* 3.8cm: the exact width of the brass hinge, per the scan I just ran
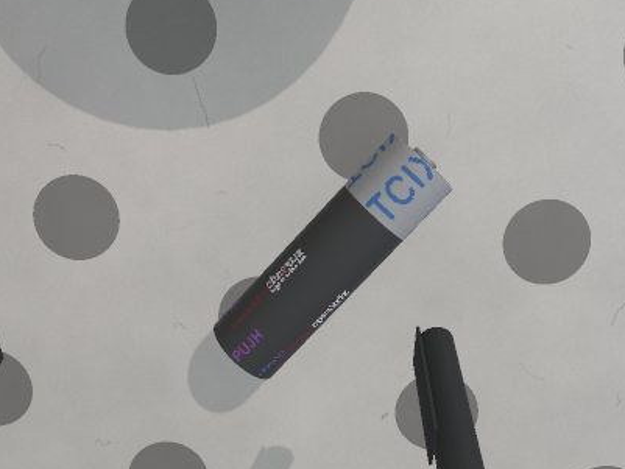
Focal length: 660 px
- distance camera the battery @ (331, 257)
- 16.3cm
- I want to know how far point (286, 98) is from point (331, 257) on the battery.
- 4.5cm
